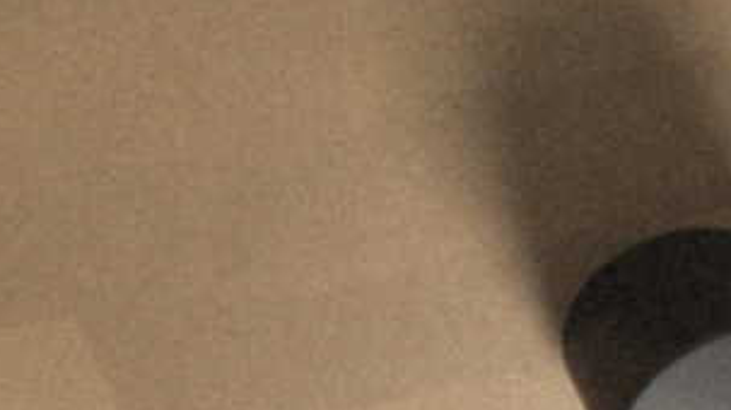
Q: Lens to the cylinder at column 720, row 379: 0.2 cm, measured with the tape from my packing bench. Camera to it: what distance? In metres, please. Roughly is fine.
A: About 0.2 meters, going by the photo. Is 0.2 cm a typo?
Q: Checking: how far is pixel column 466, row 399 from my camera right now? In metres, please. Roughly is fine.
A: Looks like 0.24 meters.
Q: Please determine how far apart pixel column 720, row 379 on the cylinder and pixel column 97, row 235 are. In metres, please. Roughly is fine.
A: Just about 0.12 meters.
